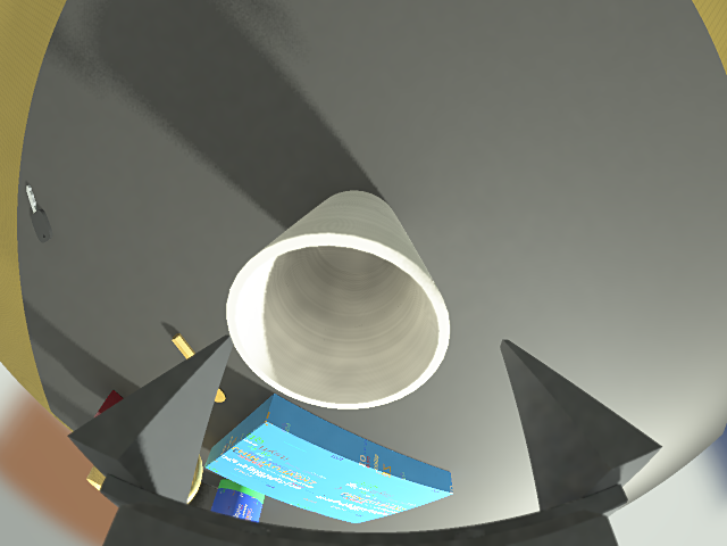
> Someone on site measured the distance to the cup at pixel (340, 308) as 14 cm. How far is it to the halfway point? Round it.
7 cm
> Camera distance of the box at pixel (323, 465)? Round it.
approximately 23 cm
